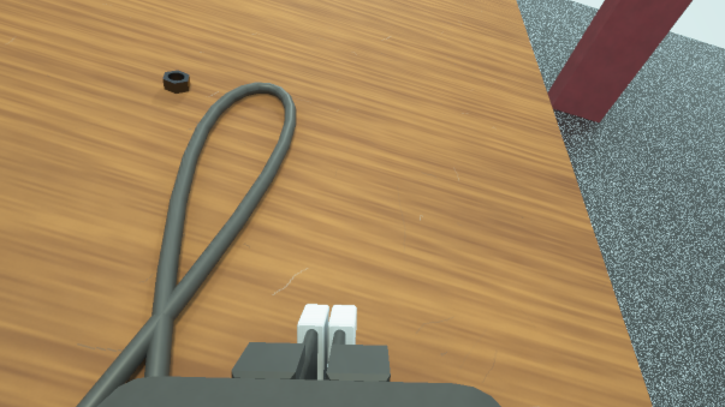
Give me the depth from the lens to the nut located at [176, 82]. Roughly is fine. It's about 22 centimeters away.
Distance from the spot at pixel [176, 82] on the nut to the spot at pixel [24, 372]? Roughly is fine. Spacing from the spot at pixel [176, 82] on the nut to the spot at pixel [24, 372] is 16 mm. 16 mm can't be right. It looks like about 16 centimeters.
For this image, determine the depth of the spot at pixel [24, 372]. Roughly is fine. Approximately 11 centimeters.
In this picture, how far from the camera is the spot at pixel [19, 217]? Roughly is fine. It's roughly 15 centimeters from the lens.
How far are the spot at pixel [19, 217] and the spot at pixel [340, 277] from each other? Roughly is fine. That's roughly 12 centimeters.
